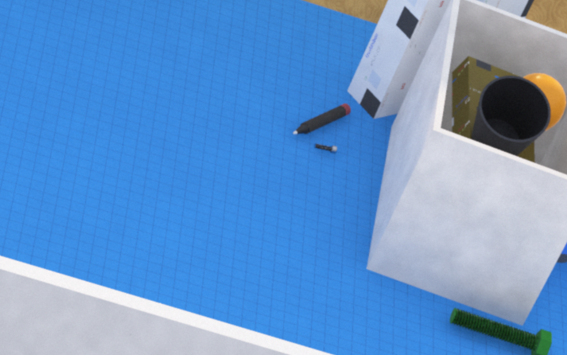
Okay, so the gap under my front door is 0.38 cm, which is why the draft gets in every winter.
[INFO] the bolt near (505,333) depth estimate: 338 cm
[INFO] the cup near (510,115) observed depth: 344 cm
